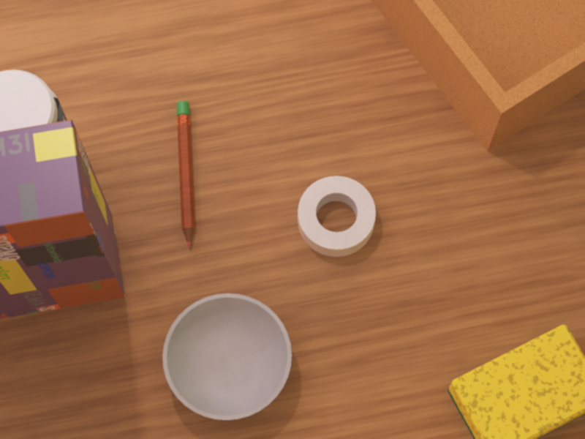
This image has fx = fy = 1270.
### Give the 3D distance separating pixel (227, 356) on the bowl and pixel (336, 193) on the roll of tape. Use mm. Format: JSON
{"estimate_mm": 150}

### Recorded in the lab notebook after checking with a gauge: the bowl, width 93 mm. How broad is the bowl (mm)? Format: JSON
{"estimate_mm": 93}

